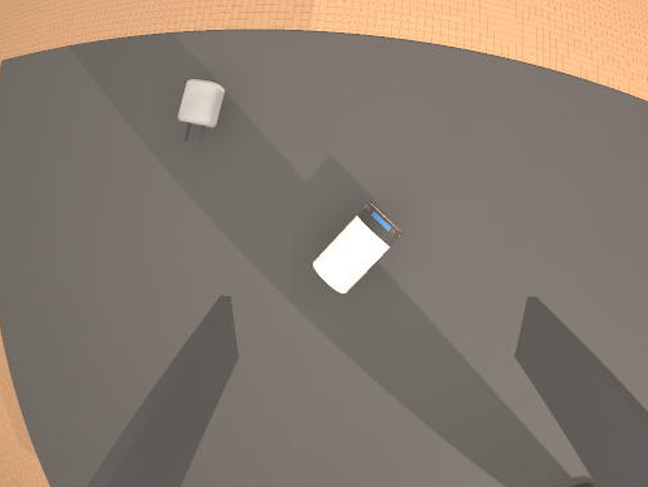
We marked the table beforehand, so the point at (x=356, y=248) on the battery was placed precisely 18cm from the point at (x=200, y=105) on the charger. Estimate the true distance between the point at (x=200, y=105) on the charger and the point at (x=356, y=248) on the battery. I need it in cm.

18cm

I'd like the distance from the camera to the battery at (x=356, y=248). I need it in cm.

About 29.8cm

